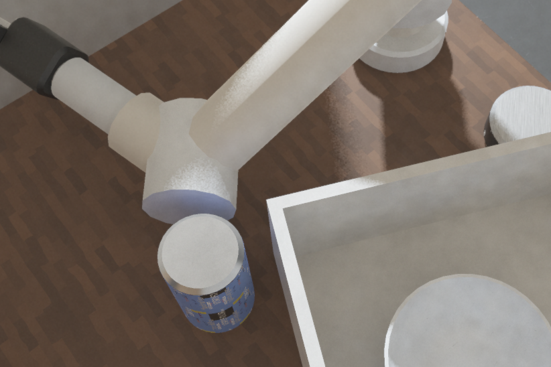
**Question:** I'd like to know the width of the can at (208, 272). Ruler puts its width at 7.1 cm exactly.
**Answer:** 7.1 cm

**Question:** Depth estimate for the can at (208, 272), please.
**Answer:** 63.3 cm

